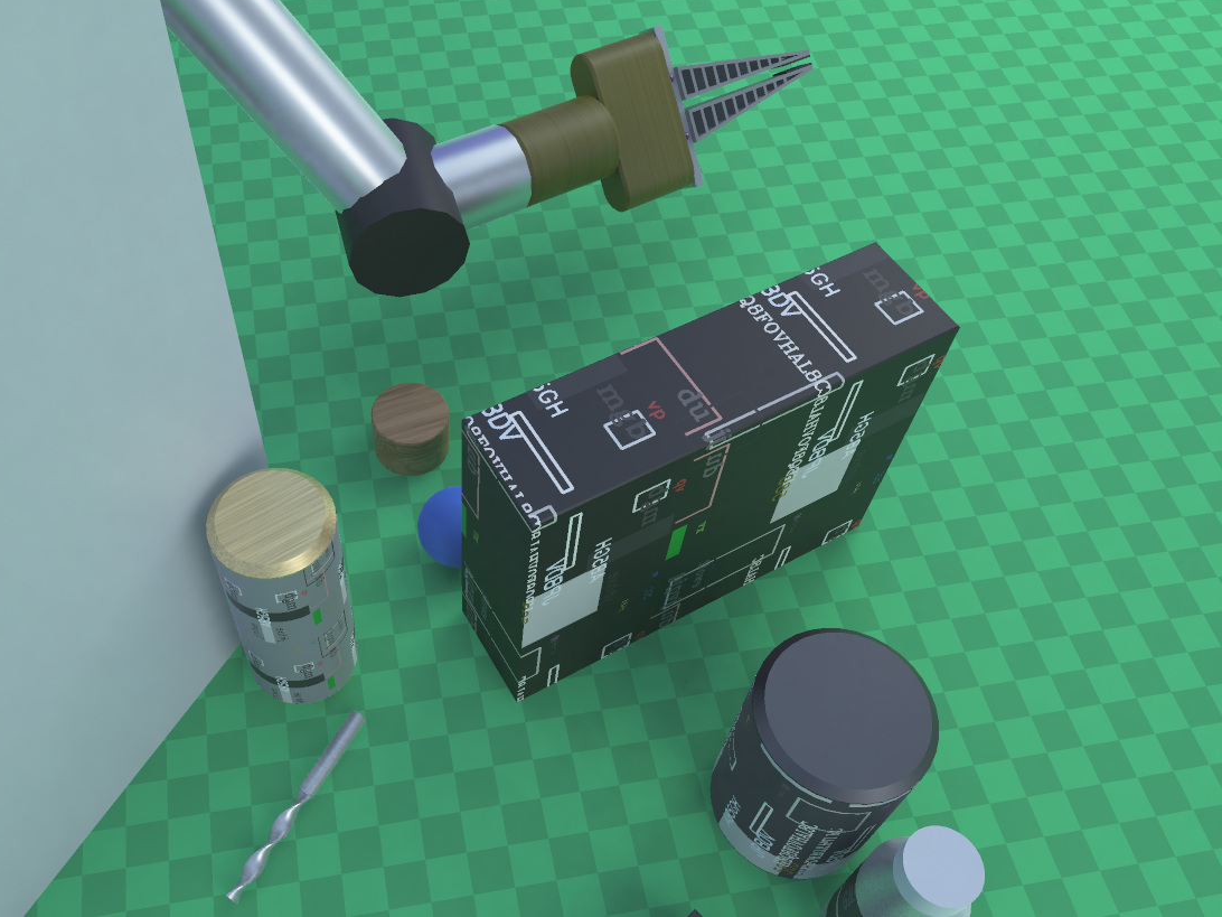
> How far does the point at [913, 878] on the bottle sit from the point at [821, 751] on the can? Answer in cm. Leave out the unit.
5.4
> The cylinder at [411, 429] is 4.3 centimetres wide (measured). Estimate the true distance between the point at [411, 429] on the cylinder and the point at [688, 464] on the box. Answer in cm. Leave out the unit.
22
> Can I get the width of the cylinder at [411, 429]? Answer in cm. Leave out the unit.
4.3
